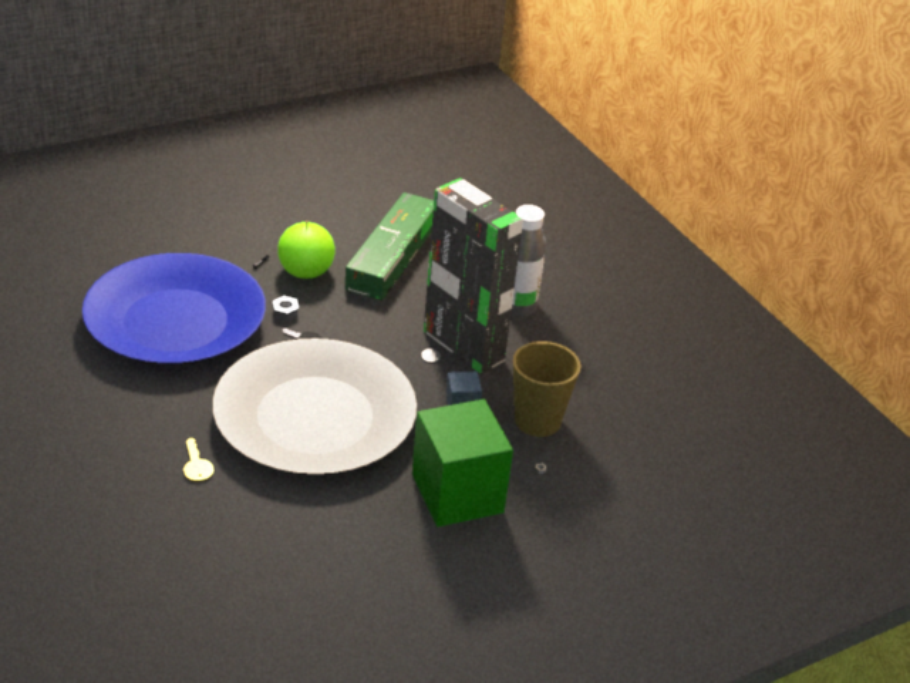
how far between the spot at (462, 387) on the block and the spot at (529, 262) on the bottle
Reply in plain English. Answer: Approximately 0.6ft.
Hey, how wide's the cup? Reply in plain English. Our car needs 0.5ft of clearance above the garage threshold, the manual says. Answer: Close to 0.2ft.
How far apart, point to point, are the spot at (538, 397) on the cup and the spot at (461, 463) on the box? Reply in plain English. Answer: roughly 0.5ft
